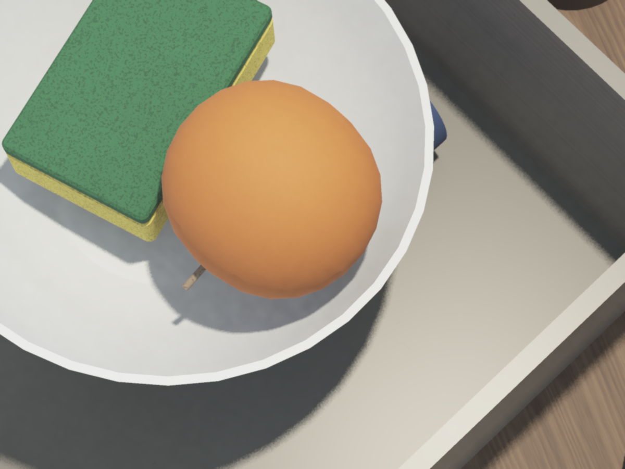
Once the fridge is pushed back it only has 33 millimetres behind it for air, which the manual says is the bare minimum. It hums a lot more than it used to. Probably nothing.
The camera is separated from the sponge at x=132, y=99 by 636 millimetres.
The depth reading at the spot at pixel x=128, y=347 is 631 millimetres.
